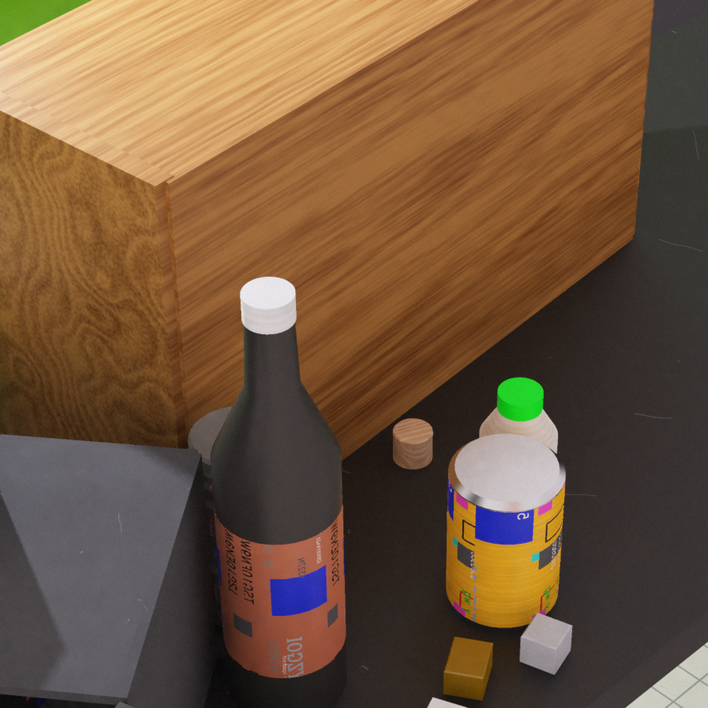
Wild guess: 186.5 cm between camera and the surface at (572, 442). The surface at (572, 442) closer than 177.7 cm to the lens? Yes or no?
Yes

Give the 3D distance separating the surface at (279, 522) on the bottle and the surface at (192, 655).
About 11.9 cm

